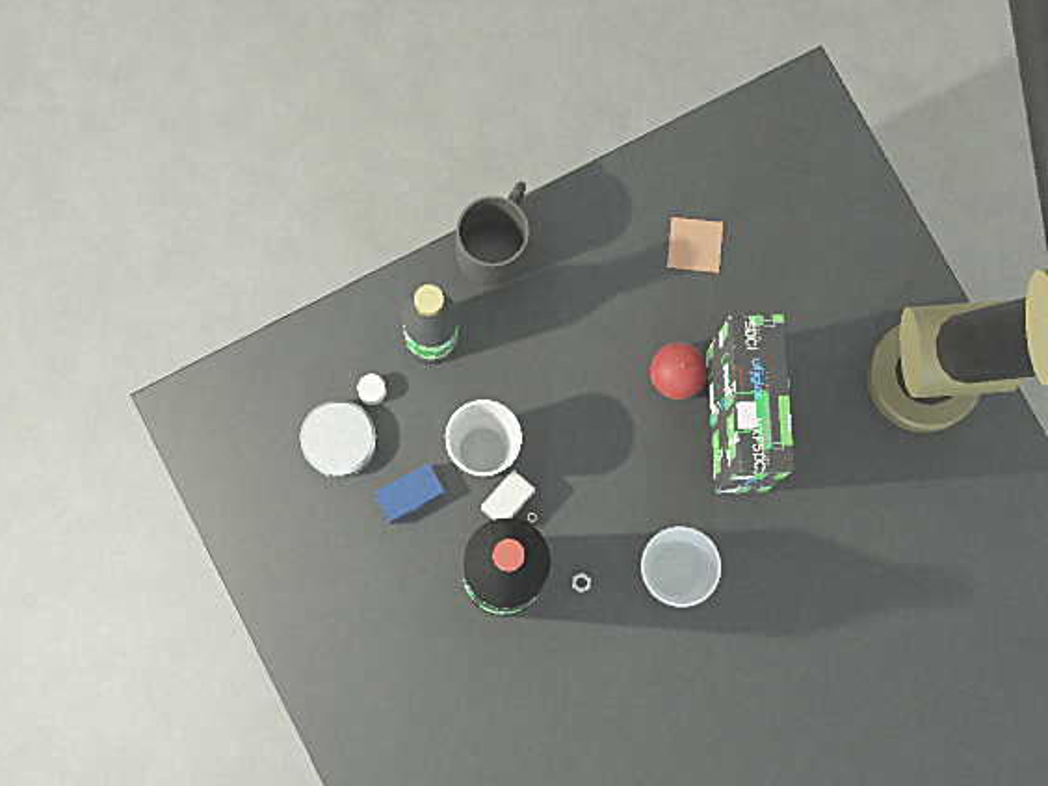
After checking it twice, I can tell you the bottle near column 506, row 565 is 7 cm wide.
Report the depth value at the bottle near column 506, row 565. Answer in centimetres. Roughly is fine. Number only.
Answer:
172
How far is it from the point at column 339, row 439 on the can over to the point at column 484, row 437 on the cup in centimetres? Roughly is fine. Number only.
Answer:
14
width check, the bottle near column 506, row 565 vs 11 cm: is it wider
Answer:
Nope.
